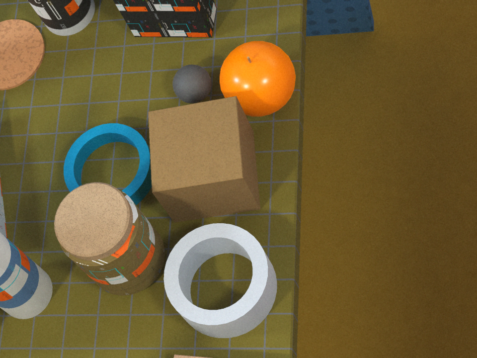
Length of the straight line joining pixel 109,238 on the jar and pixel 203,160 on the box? About 5 in
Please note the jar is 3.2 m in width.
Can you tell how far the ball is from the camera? About 48.8 in
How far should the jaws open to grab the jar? I think there's been a mix-up: it looks like 3.2 in, not 3.2 m.
